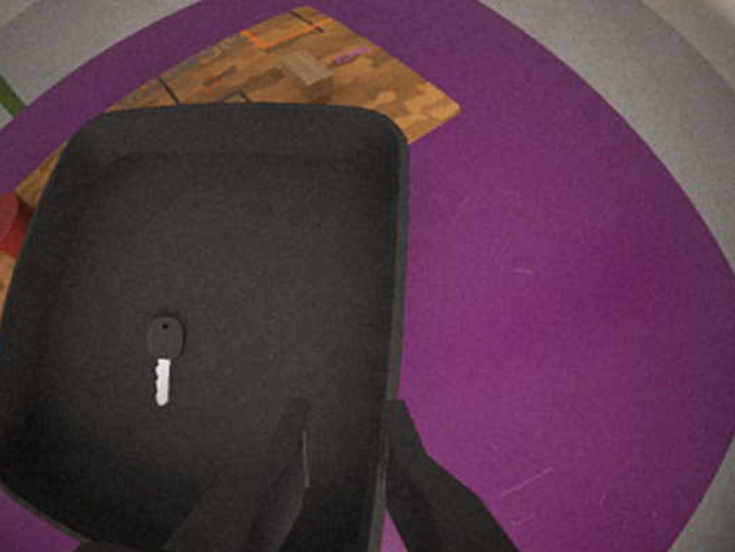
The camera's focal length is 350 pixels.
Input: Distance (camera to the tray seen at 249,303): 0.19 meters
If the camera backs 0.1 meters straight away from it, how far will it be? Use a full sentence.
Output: It works out to 0.29 meters.
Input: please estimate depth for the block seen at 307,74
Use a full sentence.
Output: The z-distance from the camera to the block seen at 307,74 is 0.234 meters.
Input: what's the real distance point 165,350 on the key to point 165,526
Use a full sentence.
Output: The straight-line distance between point 165,350 on the key and point 165,526 is 0.108 meters.
